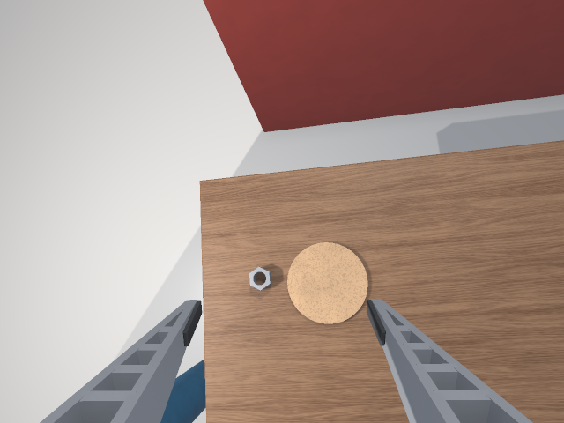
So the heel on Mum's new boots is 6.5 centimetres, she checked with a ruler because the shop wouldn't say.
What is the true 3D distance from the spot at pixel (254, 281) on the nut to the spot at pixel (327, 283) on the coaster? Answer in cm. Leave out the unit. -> 9.2
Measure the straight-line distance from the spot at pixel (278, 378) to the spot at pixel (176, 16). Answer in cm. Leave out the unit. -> 138.7
